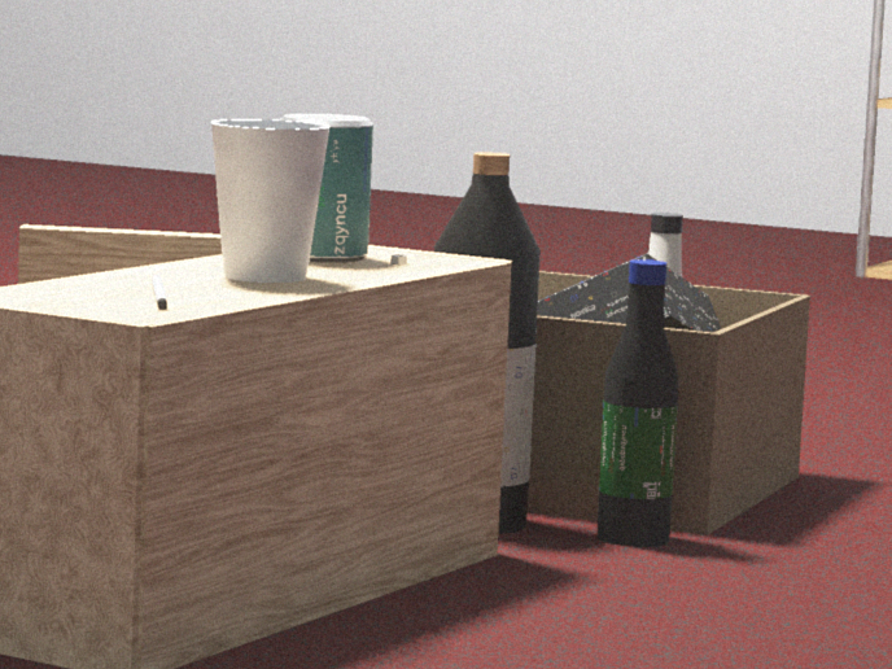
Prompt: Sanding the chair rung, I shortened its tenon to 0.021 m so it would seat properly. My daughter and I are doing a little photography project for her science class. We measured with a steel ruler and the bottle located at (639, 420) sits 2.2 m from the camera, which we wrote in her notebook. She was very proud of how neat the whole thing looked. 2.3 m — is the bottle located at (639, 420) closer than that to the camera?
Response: Yes

